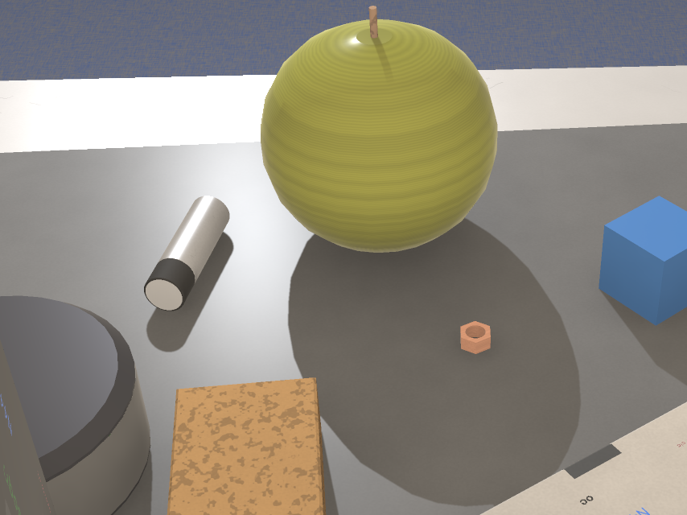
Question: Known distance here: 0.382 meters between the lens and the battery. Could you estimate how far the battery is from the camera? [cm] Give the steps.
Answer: Distance ≈ 38.2 cm (from the question)
There's nothing to calculate: the depth is 38.2 cm.
